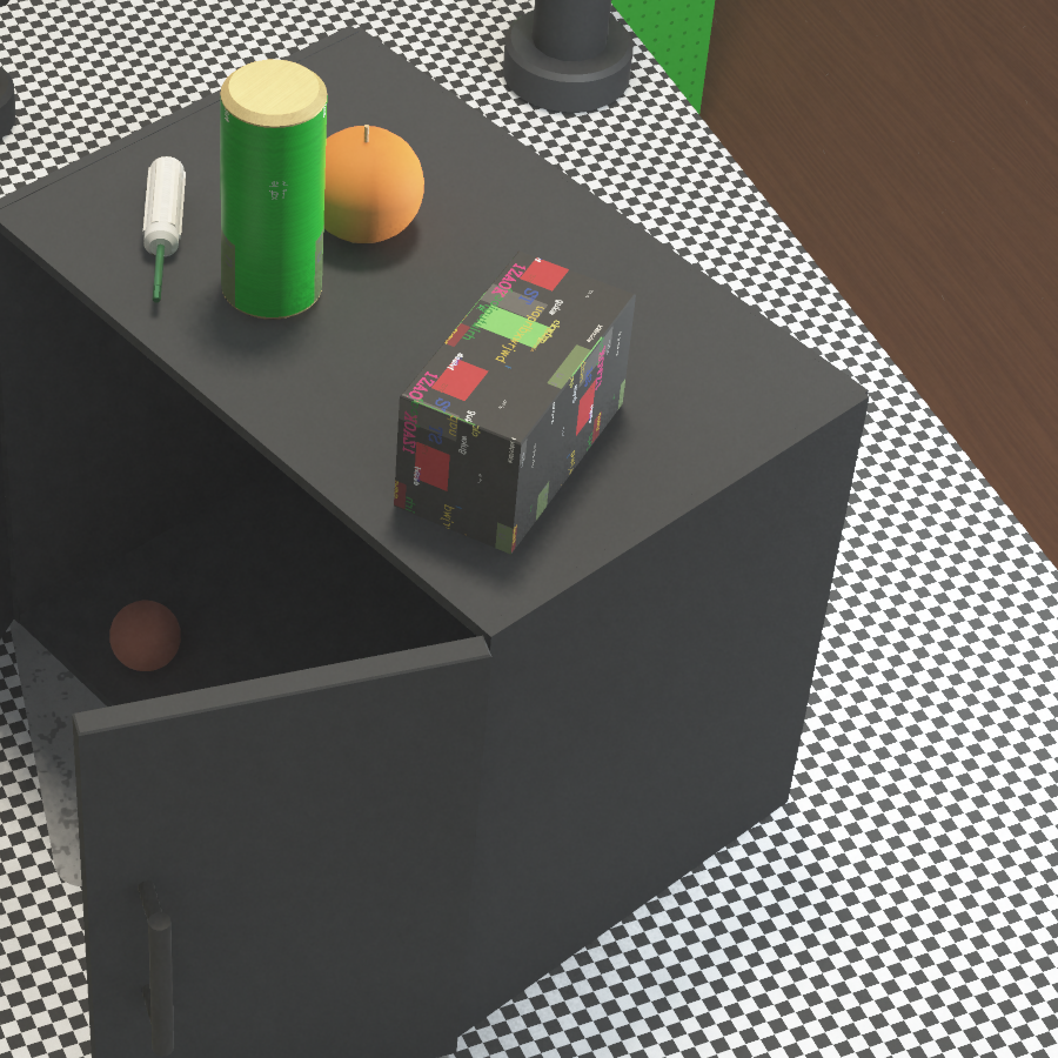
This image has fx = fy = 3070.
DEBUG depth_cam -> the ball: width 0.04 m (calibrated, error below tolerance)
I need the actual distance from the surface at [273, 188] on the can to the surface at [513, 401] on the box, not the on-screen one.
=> Measured point to point, the surface at [273, 188] on the can and the surface at [513, 401] on the box are 0.17 m apart.
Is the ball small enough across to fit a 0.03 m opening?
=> No.
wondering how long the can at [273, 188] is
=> The span of the can at [273, 188] along its longest direction is 0.13 m.
